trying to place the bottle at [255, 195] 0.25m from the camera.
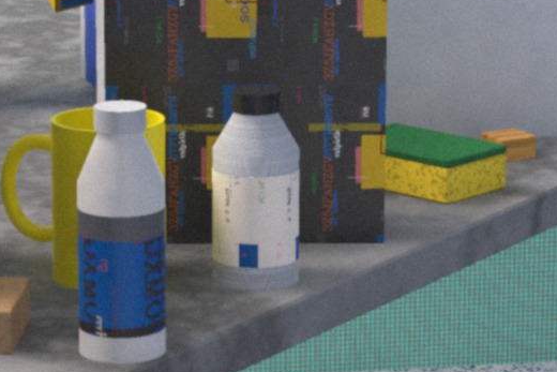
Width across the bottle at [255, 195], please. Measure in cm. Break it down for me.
Distance from the camera ≈ 158.3 cm
Edges: (212, 187), (298, 187)
Span in the image = 298 − 212 = 86 px
Focal length ≈ 2530 px
Actual span = distance from the camera × span in the image ÷ focal length = 158.3 × 86 ÷ 2530 = 5.4 cm
